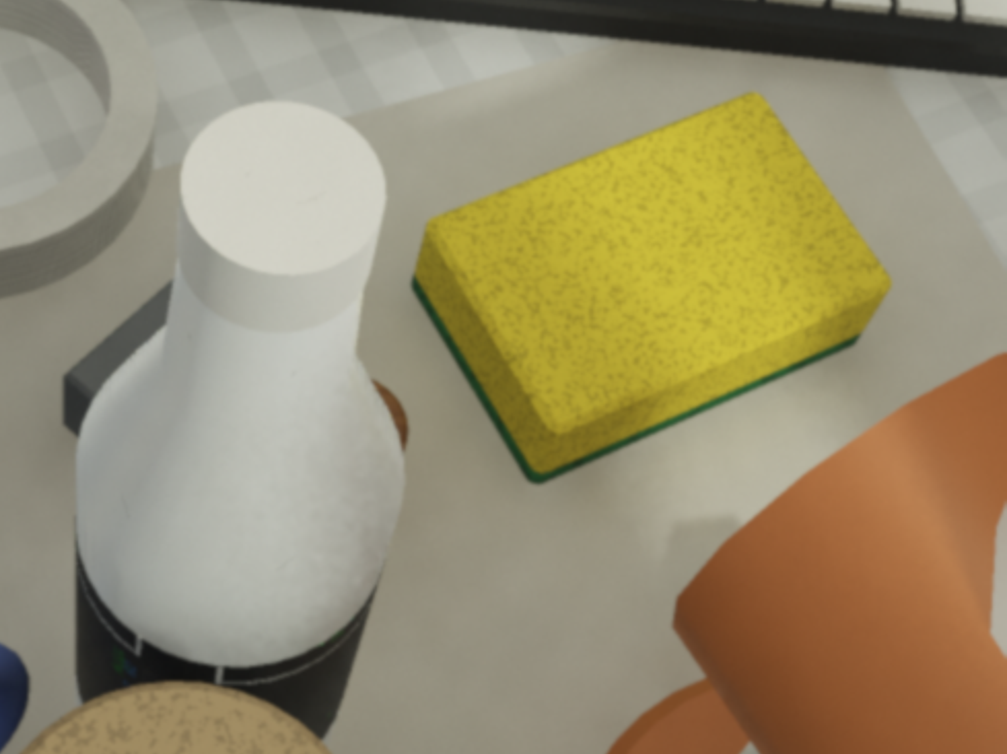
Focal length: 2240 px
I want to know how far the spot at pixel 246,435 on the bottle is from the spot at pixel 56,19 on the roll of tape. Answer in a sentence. The distance is about 0.27 m.
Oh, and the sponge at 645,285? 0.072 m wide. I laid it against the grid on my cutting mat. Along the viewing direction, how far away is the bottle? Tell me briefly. Depth: 0.363 m.
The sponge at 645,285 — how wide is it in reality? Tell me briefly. 0.072 m wide.
